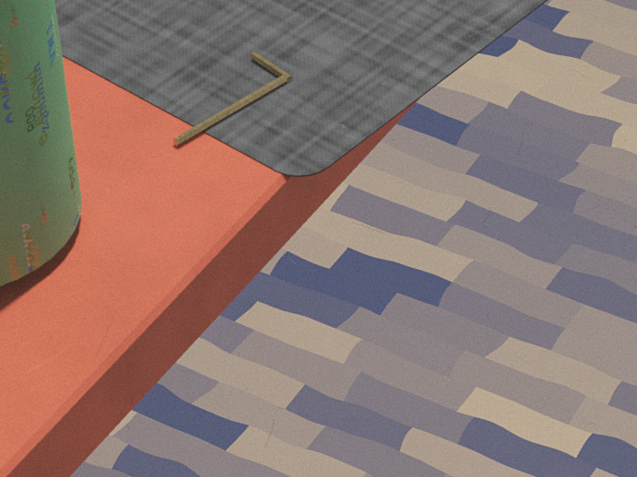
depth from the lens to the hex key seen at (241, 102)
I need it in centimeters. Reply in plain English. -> The hex key seen at (241, 102) is at a depth of 92 centimeters.
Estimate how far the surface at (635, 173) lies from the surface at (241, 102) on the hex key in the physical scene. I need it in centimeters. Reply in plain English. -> In the real scene, the surface at (241, 102) on the hex key and the surface at (635, 173) are separated by 119.3 centimeters, point to point.
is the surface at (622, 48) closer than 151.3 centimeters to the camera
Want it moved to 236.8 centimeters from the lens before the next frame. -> no
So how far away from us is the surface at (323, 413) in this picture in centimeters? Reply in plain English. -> Along the camera's viewing axis, the surface at (323, 413) is 190.3 centimeters out.
